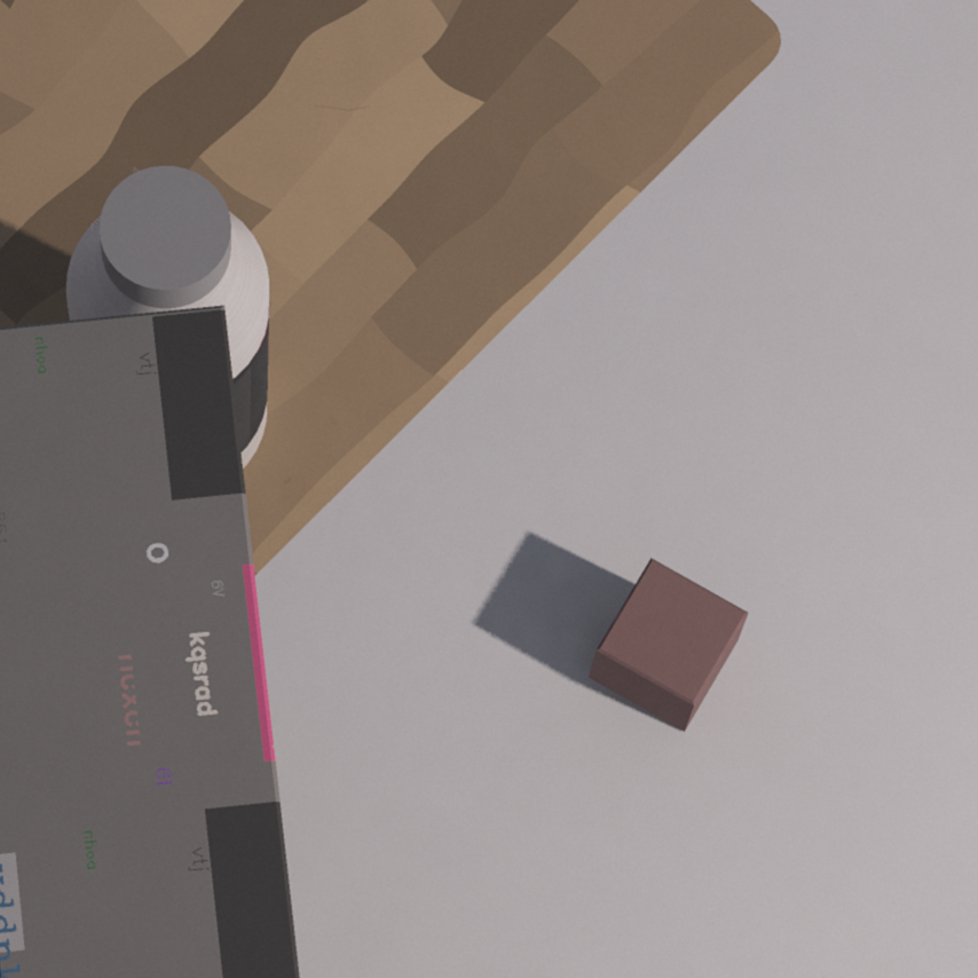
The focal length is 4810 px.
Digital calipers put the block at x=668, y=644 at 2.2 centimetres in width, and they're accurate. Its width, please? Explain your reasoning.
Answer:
Actual size ≈ 2.2 cm (as stated)
So the width is 2.2 cm.
